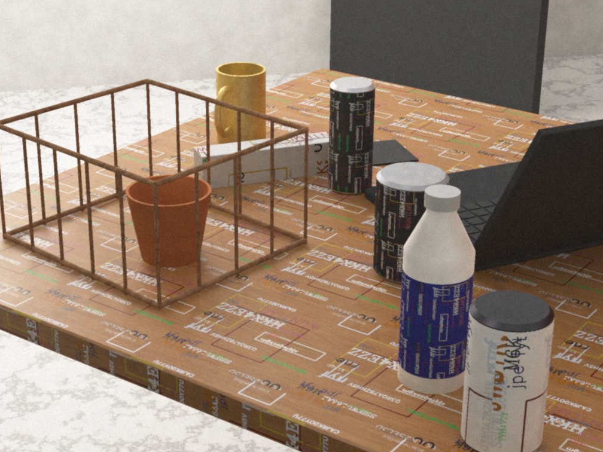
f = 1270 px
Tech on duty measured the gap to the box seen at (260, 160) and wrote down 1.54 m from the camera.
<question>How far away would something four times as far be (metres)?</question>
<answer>6.16 m</answer>
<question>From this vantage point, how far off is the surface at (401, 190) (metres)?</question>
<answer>1.25 m</answer>
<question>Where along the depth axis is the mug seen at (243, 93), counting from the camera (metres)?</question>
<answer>1.63 m</answer>
